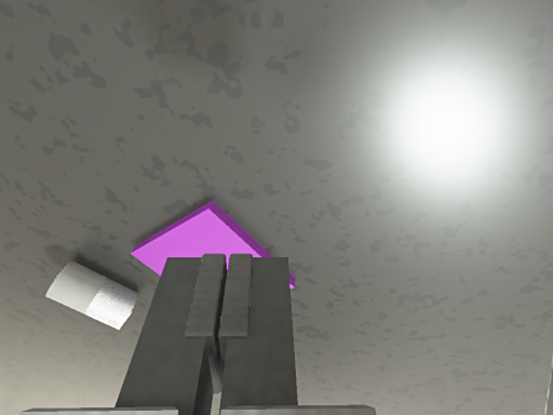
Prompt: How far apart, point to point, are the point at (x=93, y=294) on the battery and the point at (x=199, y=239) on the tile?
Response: 9.1 centimetres.

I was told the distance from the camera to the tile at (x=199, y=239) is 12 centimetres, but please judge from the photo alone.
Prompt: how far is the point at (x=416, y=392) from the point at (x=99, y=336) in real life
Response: 27.2 centimetres.

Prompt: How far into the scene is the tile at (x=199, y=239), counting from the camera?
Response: 18.9 centimetres.

